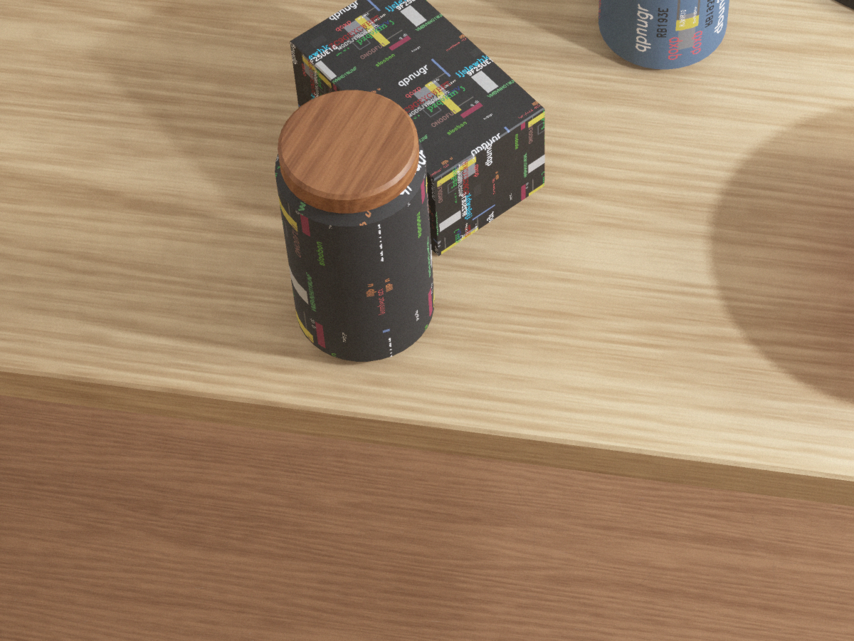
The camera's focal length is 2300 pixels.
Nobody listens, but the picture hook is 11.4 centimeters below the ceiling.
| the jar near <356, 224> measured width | 7.6 centimeters |
